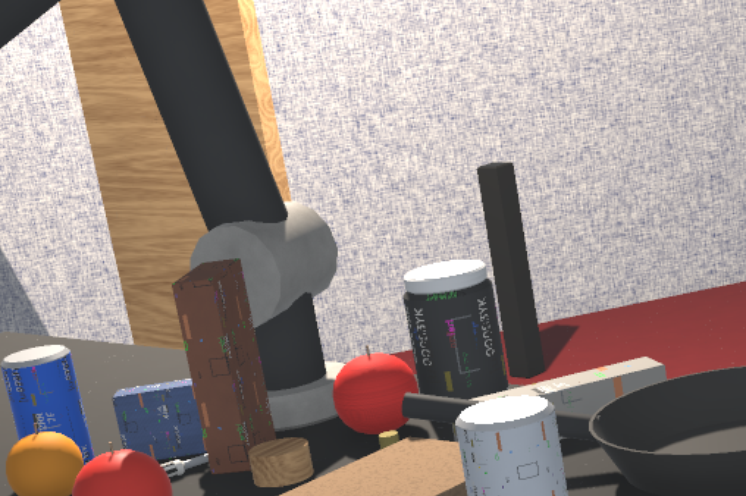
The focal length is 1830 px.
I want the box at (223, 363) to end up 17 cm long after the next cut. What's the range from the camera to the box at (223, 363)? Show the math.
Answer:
Physical span ≈ 19.4 cm
Opposite edges: (204, 262), (245, 470)
Span in pixels = √((245 − 204)² + (470 − 262)²) = 212 px
Distance from the camera = focal length × physical span ÷ span in pixels = 1830 × 19.4 ÷ 212 = 167.5 cm
